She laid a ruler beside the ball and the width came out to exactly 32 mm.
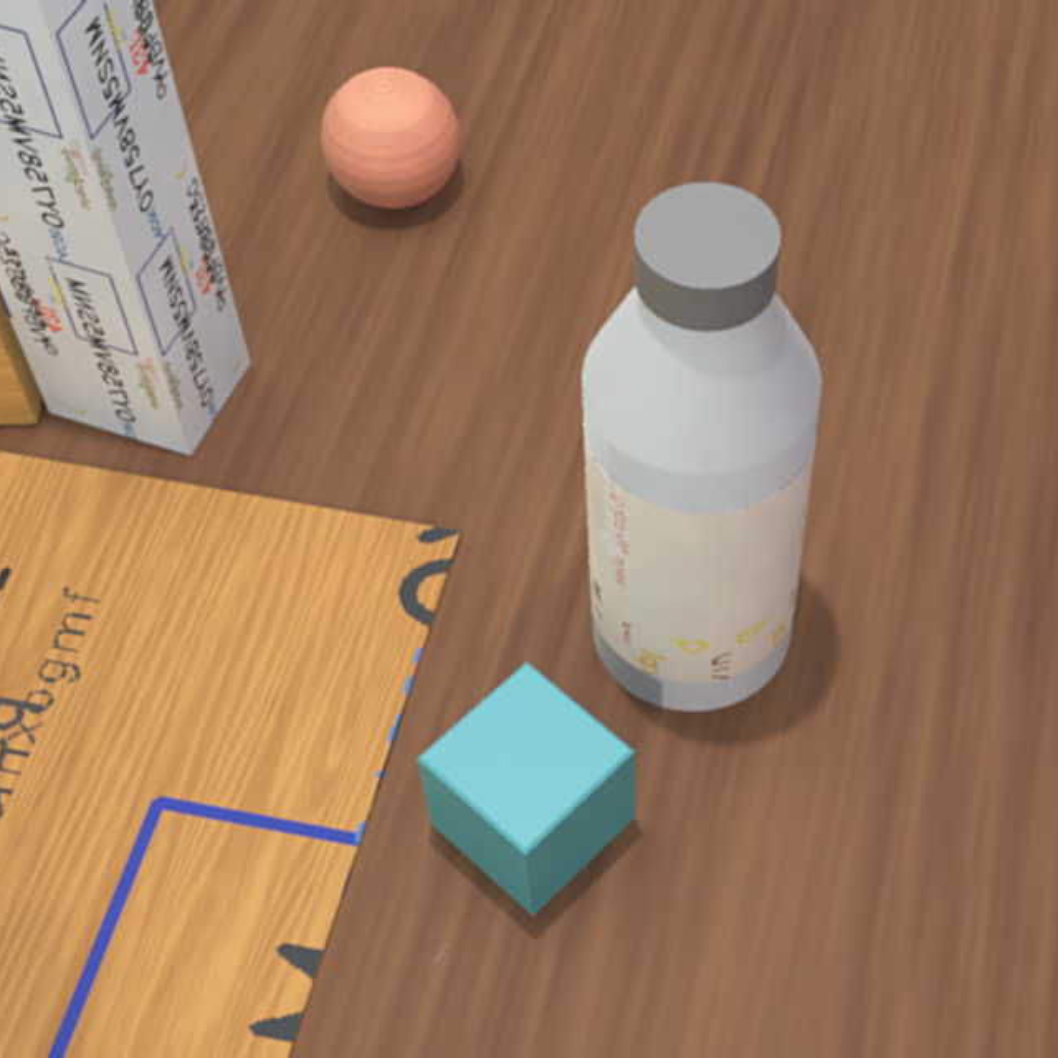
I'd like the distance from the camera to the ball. About 424 mm.
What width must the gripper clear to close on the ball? 32 mm.
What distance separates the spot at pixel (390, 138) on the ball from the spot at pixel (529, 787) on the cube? About 173 mm.
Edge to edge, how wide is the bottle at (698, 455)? About 40 mm.
